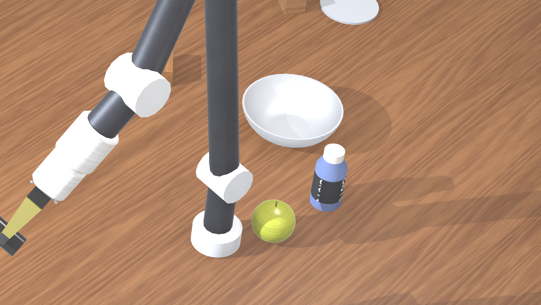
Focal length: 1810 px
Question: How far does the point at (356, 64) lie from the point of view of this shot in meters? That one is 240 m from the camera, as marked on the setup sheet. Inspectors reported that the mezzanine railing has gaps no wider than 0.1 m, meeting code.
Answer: 240 m can't be right. It looks like about 2.9 m.

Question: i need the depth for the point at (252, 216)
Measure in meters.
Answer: About 2.56 m

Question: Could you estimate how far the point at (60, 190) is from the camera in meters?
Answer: About 2.15 m

